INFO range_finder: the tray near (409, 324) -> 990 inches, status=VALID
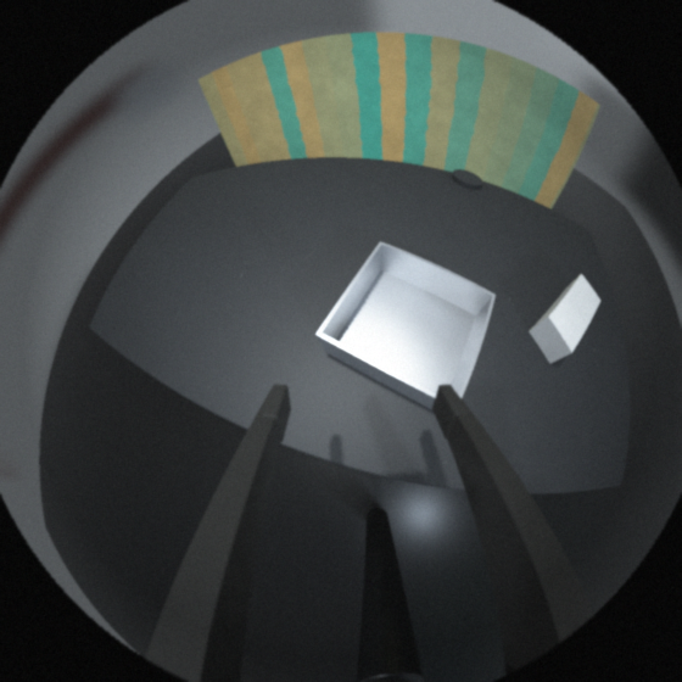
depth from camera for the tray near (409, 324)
I think there's been a mix-up: it looks like 8.9 inches, not 990 inches.

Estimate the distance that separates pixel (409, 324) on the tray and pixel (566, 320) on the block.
About 7.3 inches

